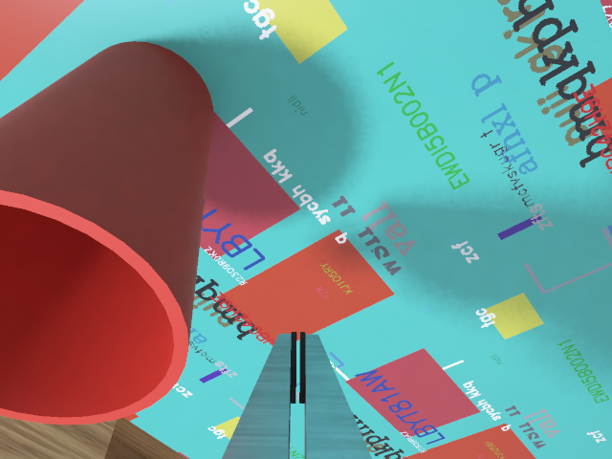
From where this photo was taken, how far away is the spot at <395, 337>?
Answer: about 0.26 m
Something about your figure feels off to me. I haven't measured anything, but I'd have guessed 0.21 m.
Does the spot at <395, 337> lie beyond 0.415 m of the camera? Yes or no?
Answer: no
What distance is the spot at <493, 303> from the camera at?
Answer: about 0.246 m
